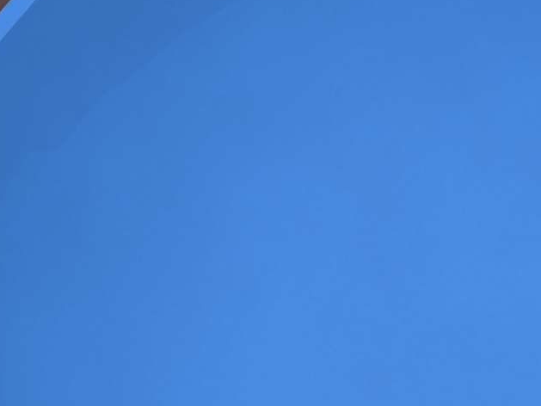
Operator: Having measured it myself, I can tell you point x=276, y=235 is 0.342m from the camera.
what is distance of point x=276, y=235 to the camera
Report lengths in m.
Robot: 0.342 metres
